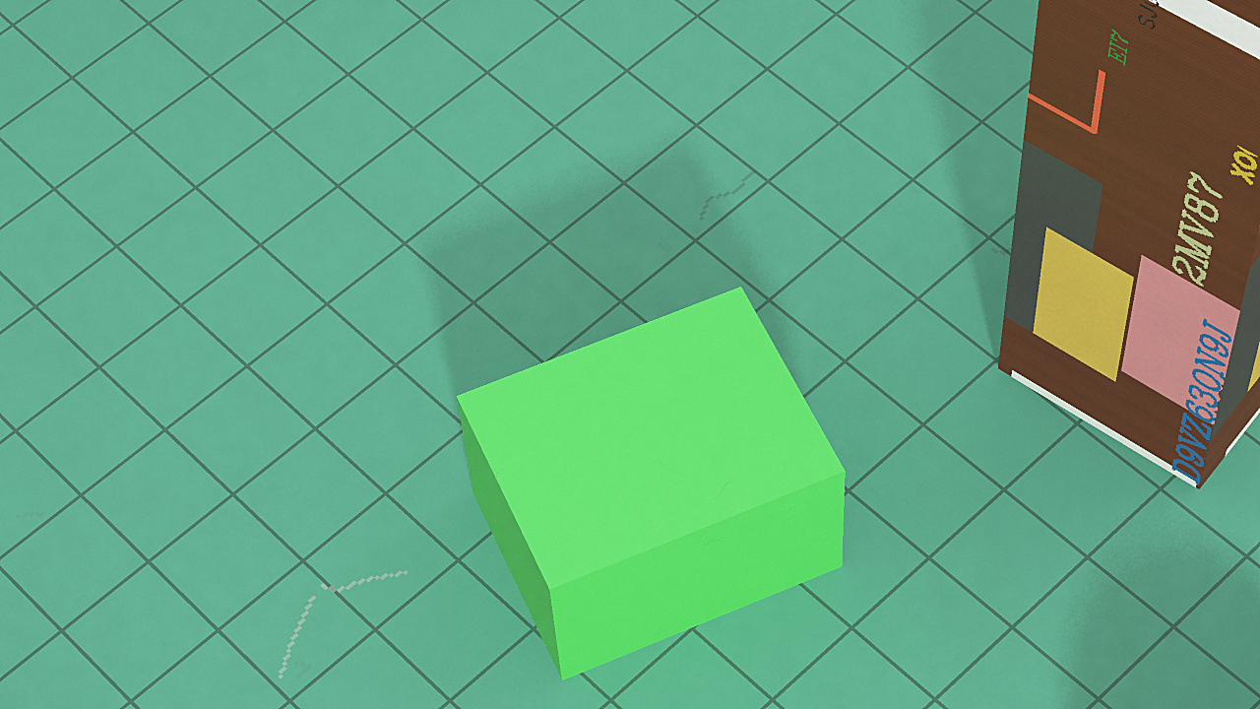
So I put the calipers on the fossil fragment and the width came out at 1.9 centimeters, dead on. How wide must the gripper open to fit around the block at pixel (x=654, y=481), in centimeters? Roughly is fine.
Roughly 5 centimeters
